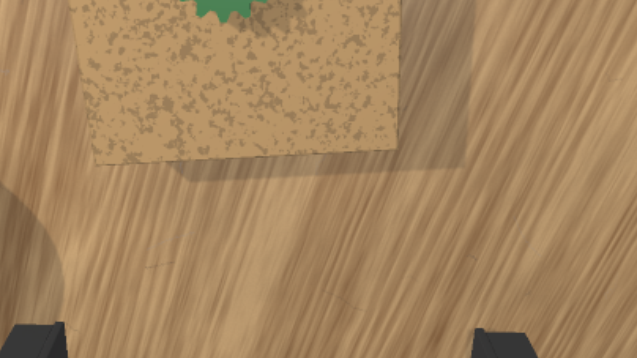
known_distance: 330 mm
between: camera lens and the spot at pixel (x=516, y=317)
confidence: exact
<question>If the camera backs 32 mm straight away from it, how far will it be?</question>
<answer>362 mm</answer>
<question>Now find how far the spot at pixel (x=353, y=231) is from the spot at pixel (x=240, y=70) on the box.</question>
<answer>103 mm</answer>
